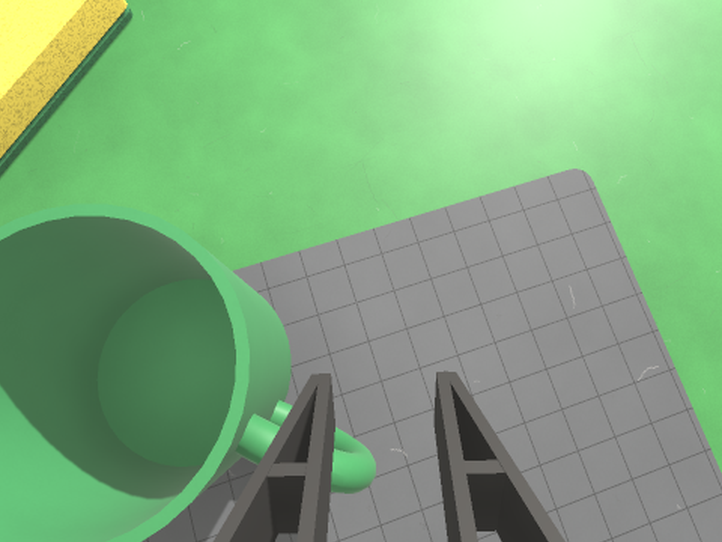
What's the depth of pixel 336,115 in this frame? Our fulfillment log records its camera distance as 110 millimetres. 110 millimetres.
